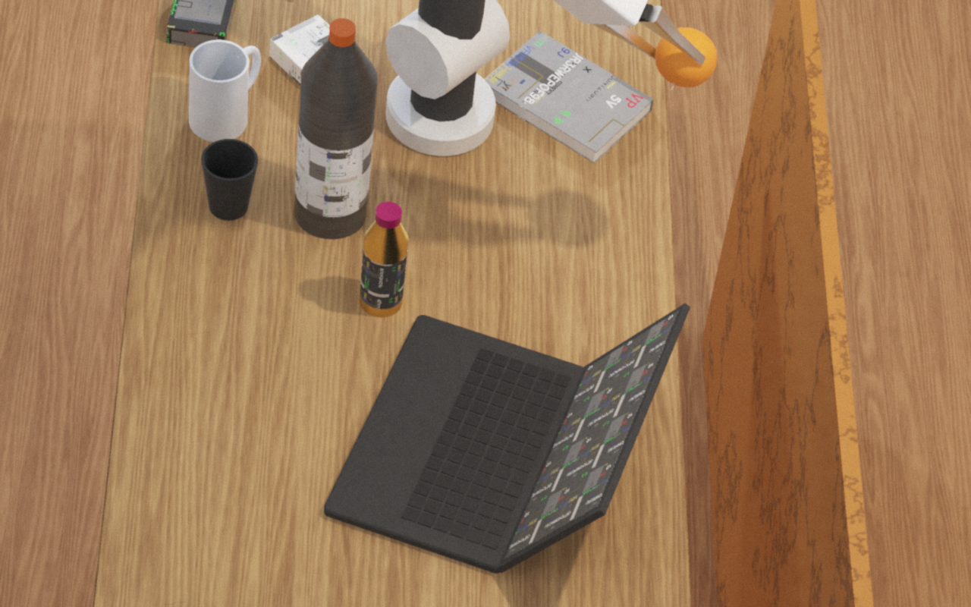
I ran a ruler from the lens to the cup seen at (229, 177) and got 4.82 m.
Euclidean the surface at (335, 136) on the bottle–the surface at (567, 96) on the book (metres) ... 0.55
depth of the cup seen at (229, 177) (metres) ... 4.82
